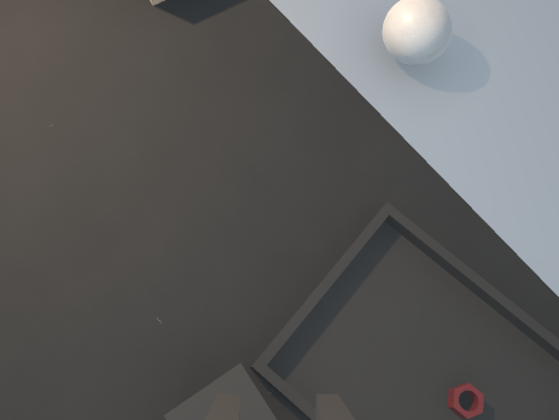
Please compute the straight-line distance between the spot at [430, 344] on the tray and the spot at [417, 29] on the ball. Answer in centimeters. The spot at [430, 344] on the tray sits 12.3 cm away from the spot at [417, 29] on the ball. 12.3 cm
